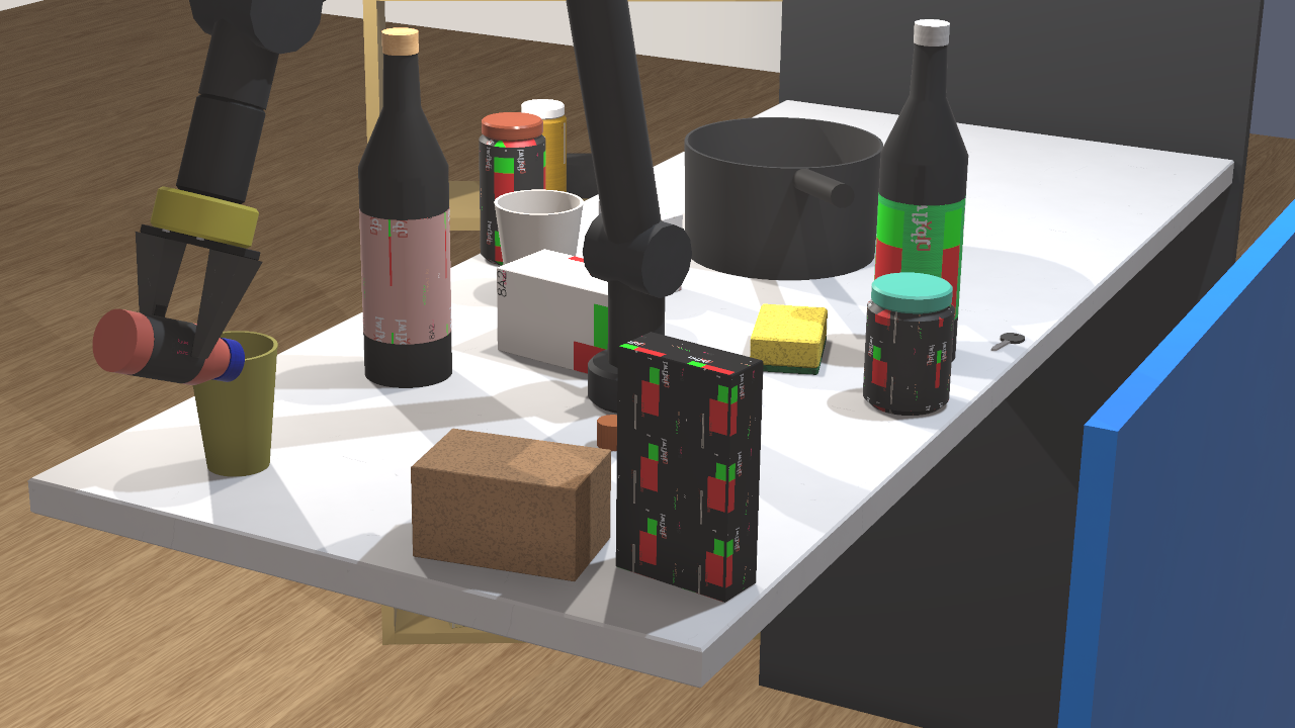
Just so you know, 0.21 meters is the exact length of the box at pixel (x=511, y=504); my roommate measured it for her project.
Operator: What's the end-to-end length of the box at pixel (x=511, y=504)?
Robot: 0.21 meters
